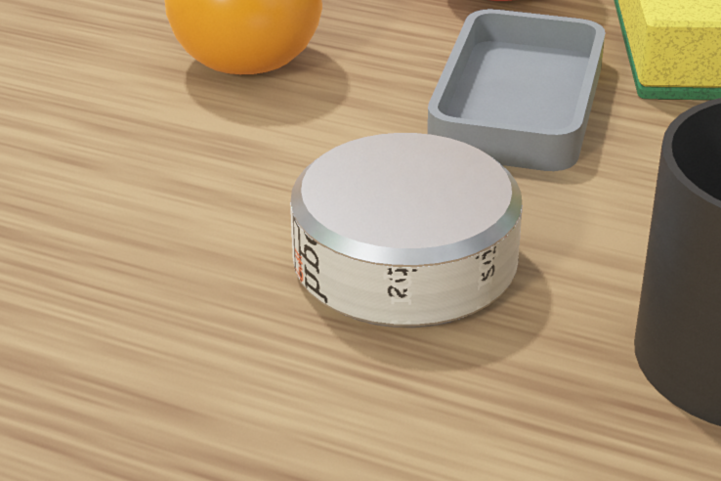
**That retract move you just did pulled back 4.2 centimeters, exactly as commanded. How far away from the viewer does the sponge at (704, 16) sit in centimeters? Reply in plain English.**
The distance from the camera to the sponge at (704, 16) is 60.9 centimeters.

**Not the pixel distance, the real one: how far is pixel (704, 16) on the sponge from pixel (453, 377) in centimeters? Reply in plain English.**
The segment joining pixel (704, 16) on the sponge and pixel (453, 377) has a length of 23.3 centimeters.

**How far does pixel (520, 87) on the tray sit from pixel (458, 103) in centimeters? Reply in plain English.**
The Euclidean distance from pixel (520, 87) on the tray to pixel (458, 103) measures 3.2 centimeters.

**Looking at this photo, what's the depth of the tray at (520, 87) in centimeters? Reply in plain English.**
The camera sees the tray at (520, 87) at a depth of 63.1 centimeters.

